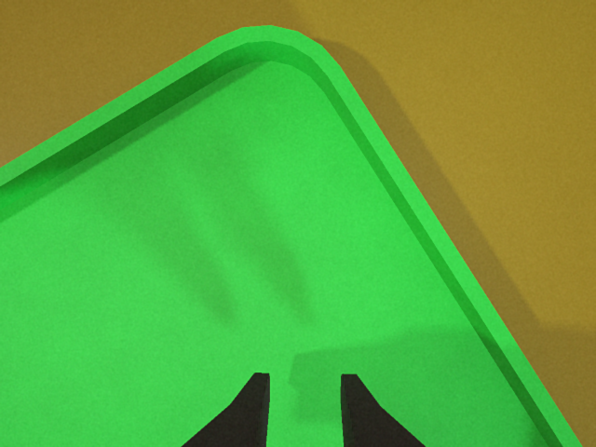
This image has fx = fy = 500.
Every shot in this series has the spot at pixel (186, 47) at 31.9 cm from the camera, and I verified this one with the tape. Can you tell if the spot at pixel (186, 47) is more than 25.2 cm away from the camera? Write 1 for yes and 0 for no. 1
